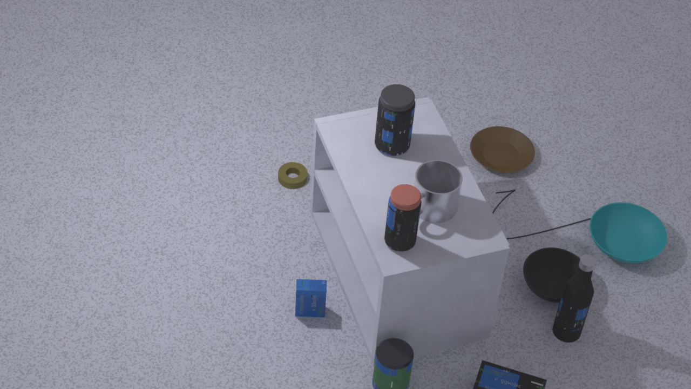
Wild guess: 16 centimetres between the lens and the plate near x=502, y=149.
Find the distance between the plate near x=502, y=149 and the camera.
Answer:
~298 centimetres
